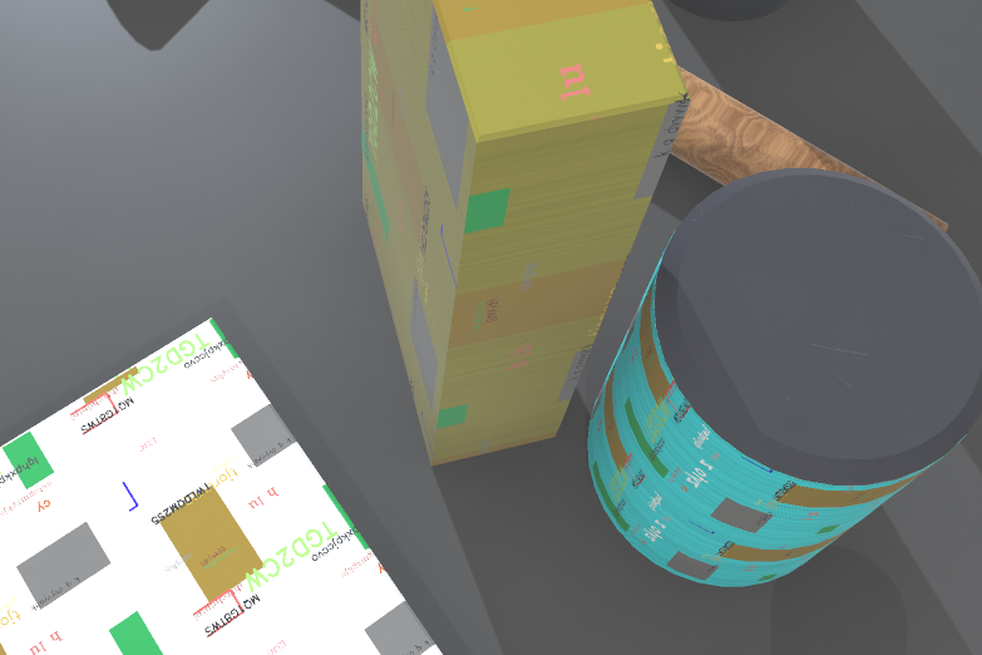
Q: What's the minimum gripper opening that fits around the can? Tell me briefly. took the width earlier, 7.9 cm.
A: The can has a width of 7.9 cm.
